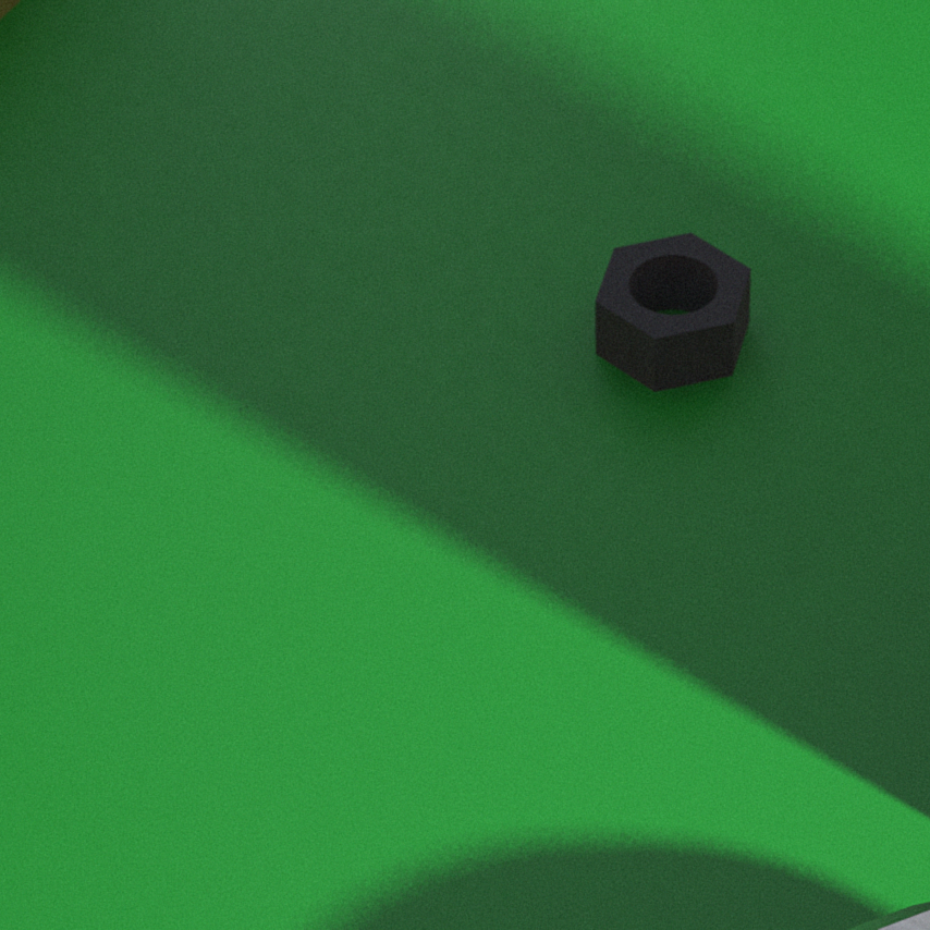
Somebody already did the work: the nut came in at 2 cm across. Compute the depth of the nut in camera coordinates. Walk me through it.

Physical size ≈ 2.0 cm (as stated)
Edge pixels: (596, 311), (749, 311)
Size in the image = 749 − 596 = 153 px
Focal length ≈ 3490 px
Depth = focal length × physical size ÷ size in the image = 3490 × 2.0 ÷ 153 = 45.6 cm
